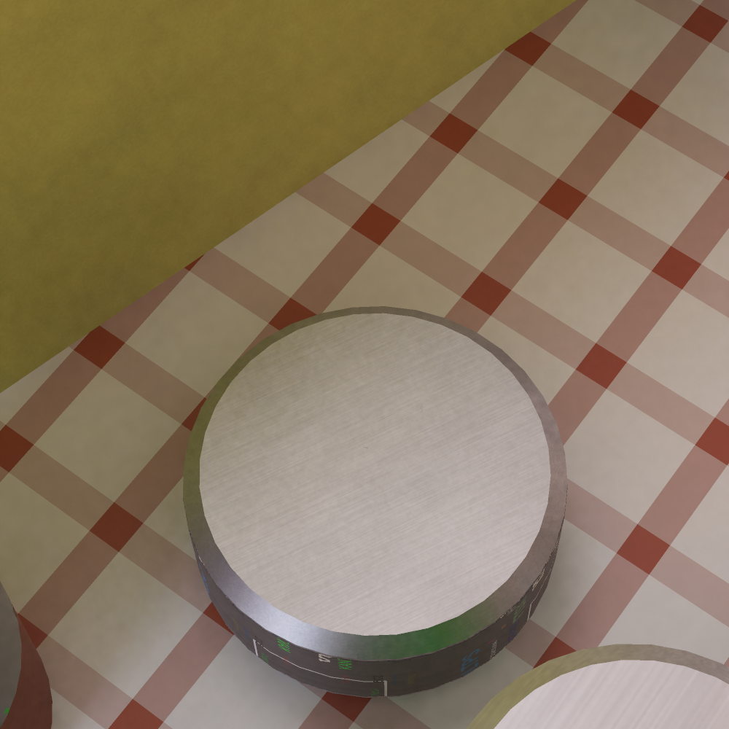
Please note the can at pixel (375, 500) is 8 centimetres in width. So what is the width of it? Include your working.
Real size ≈ 8.0 cm (your figure)
Answer: 8.0 cm
